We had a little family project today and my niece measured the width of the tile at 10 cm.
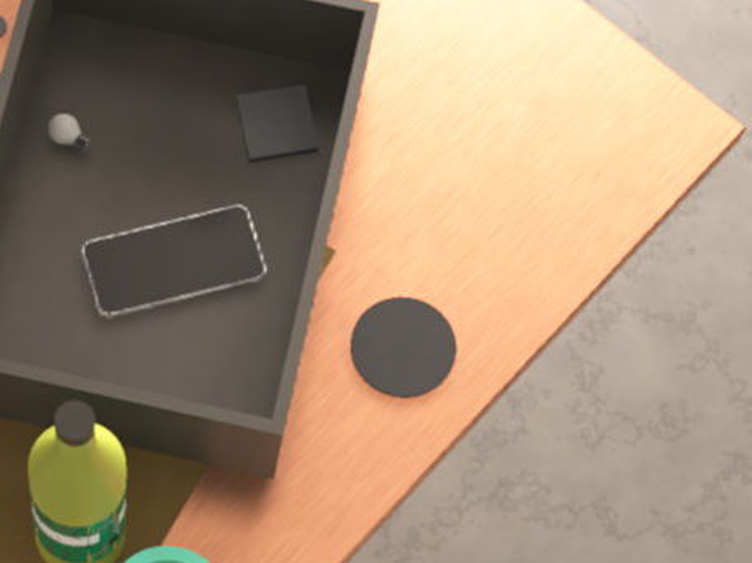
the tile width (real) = 10 cm.
